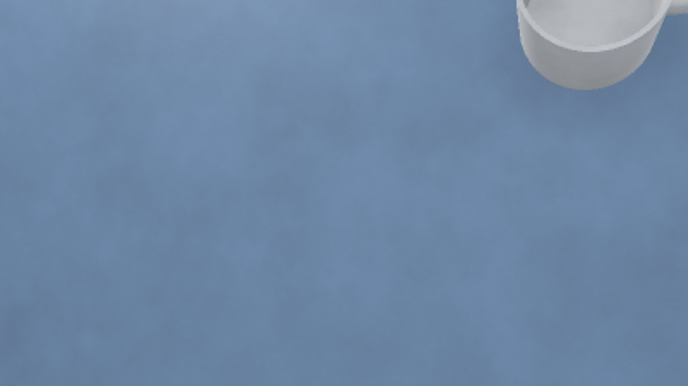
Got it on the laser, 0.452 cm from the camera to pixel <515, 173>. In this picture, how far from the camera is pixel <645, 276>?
around 0.42m
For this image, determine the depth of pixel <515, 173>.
0.452 cm can't be right. It looks like about 0.452m.
